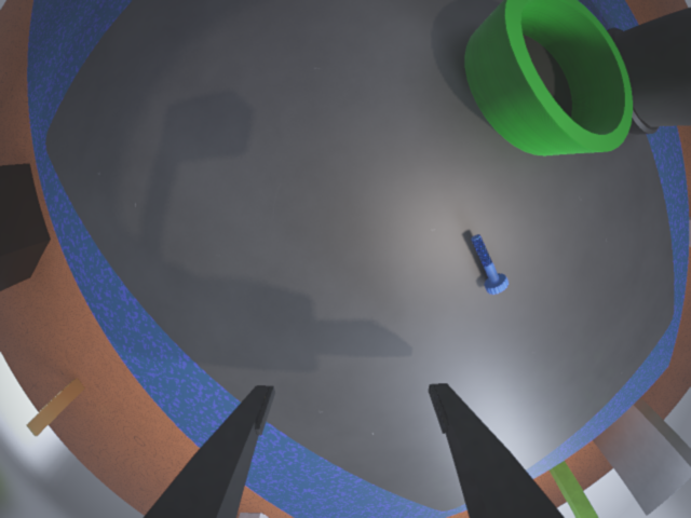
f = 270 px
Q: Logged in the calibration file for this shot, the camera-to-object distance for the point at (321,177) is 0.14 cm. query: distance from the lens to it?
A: About 0.135 m, going by the photo. Is 0.14 cm a typo?
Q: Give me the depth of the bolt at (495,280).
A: around 0.138 m
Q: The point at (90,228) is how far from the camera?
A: around 0.142 m
